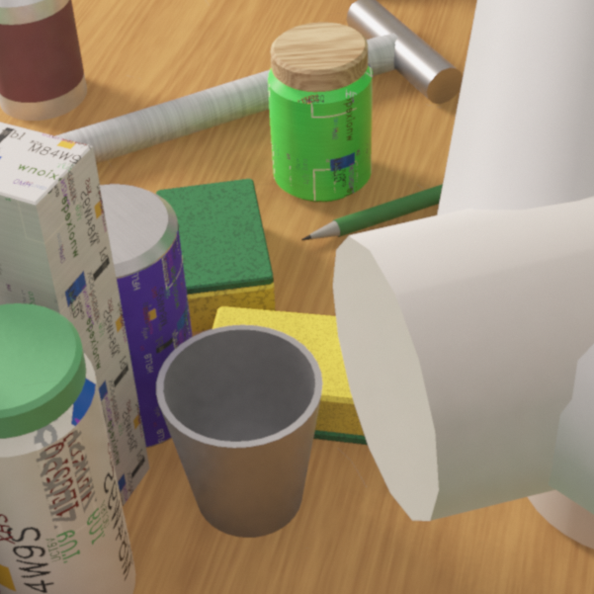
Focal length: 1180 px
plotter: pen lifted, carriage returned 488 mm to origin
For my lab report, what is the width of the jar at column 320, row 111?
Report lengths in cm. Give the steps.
Distance: about 68.6 cm
Edges: (270, 112), (371, 112)
Apparent size = 371 - 270 = 101 px
Physical size = distance * apparent size / focal length = 68.6 * 101 / 1180 = 5.9 cm
